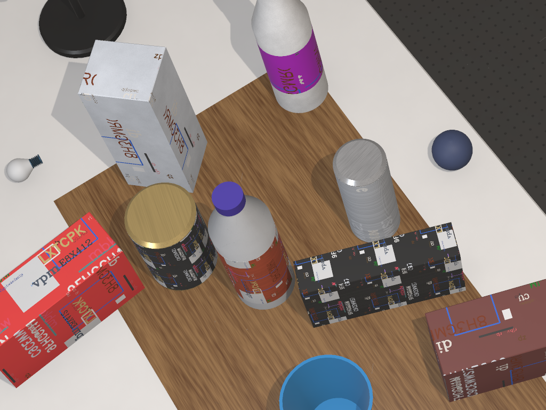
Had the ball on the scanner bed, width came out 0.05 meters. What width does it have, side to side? 0.05 meters.
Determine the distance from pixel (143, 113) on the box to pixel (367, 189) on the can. 0.28 meters.
